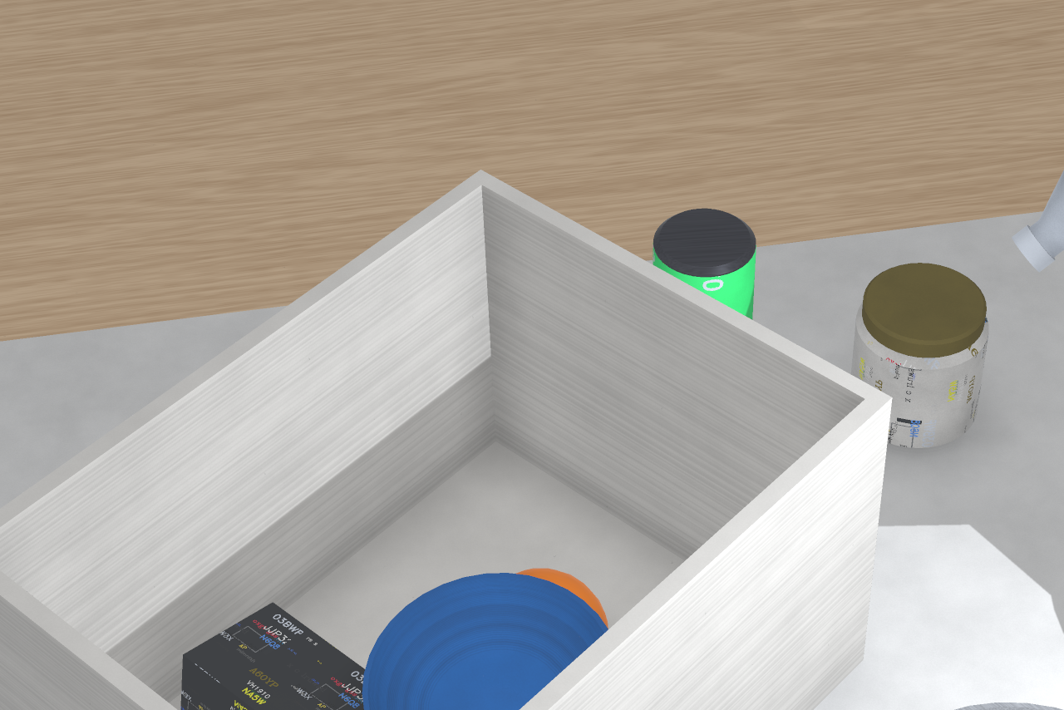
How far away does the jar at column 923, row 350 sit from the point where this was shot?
1.44 m
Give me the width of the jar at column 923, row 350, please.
0.08 m
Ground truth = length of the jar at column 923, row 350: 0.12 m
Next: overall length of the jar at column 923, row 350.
0.12 m
